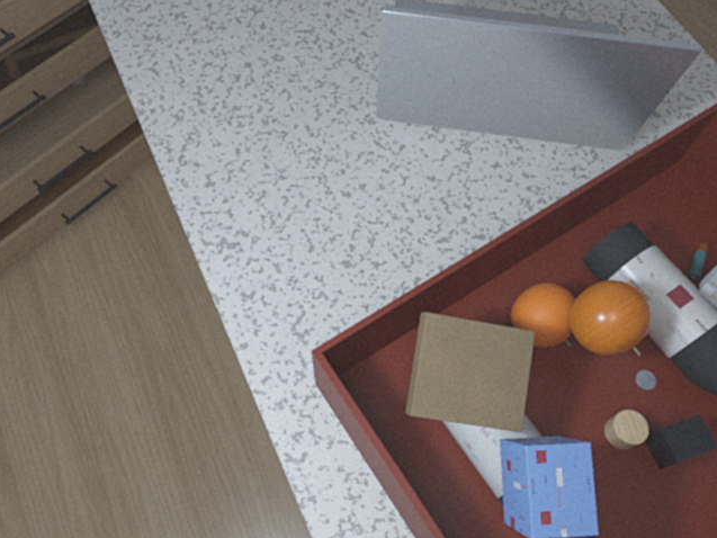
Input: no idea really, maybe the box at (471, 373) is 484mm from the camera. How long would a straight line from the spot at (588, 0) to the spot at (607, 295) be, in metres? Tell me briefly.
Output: Taking depth into account, the spot at (588, 0) and the spot at (607, 295) are 0.61 meters apart.
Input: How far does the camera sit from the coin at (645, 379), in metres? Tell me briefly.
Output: Relative to the camera, the coin at (645, 379) sits at a depth of 0.765 meters.
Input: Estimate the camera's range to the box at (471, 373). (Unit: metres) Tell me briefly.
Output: The box at (471, 373) is at a depth of 0.638 meters.
